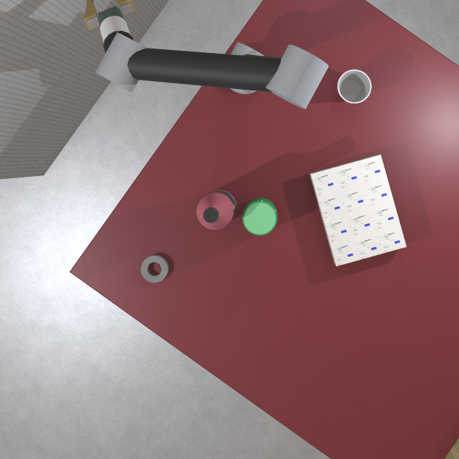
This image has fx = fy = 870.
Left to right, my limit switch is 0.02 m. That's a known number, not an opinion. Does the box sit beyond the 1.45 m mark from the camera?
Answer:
Yes.
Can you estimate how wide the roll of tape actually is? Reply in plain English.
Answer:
Looks like 0.06 m.
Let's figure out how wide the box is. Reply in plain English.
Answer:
I'd estimate 0.16 m.
